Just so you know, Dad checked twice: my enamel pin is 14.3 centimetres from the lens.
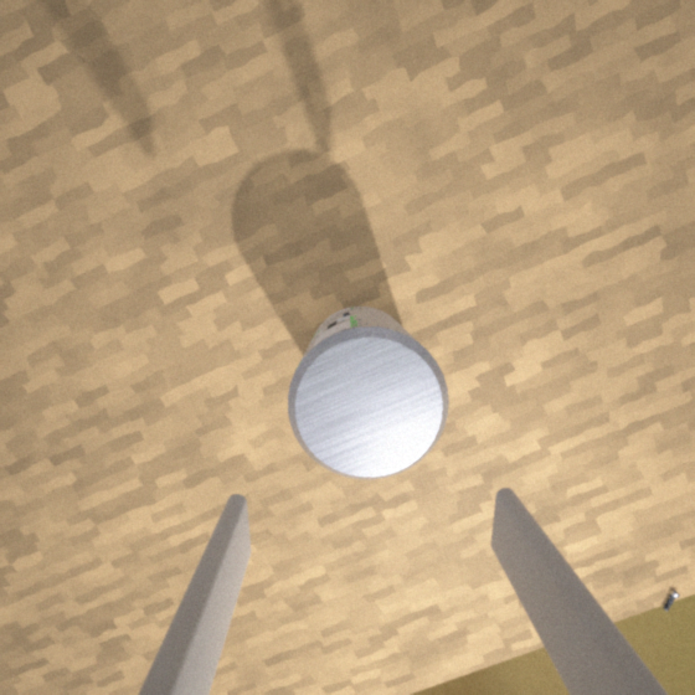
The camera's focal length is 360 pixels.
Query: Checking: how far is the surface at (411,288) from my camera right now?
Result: Around 25.8 centimetres.
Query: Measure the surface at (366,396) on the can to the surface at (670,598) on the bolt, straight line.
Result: Roughly 36.4 centimetres in a straight line.
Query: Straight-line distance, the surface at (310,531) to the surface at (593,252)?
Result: About 30.5 centimetres, straight-line.
